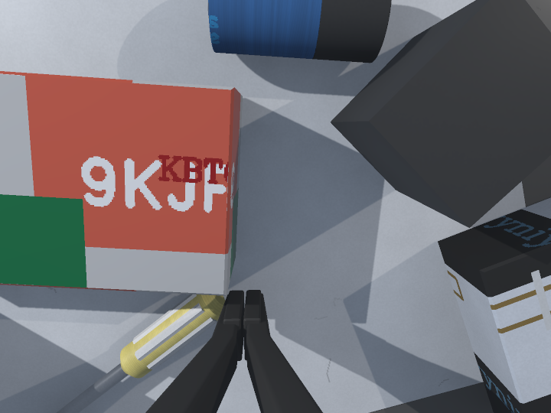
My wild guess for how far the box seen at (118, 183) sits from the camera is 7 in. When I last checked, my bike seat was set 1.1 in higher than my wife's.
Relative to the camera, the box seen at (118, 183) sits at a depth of 4 in.
